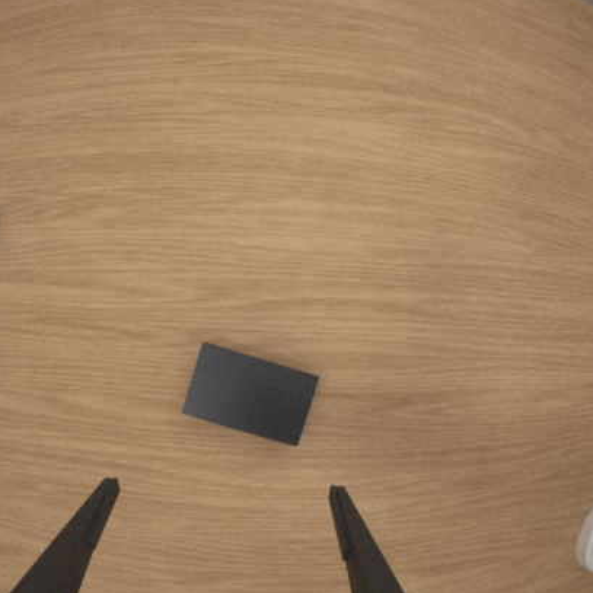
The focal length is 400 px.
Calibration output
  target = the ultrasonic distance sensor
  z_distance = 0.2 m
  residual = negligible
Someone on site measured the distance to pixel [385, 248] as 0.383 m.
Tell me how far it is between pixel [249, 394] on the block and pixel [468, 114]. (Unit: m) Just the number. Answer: 0.405
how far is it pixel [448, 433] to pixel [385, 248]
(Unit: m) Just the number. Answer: 0.197
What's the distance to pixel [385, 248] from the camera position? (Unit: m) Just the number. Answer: 0.383
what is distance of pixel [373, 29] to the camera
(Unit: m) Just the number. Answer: 0.421
